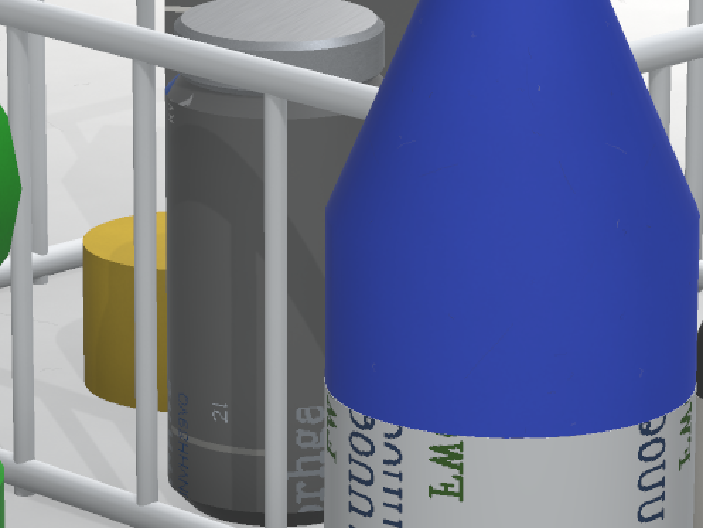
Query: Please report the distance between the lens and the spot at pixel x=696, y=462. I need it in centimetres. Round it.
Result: 139 cm
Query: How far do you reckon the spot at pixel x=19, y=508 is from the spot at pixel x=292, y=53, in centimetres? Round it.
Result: 15 cm
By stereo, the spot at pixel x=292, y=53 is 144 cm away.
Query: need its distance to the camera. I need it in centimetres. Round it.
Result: 144 cm
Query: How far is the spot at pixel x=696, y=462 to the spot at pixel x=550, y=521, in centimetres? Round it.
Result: 31 cm
